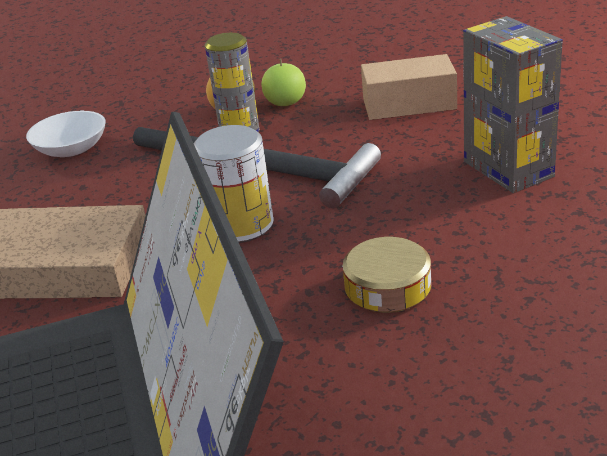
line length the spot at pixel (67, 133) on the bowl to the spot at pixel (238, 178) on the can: 16 inches
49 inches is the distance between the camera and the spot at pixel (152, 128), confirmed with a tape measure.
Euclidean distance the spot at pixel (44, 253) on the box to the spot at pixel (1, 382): 6.5 inches
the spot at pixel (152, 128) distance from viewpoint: 49 inches
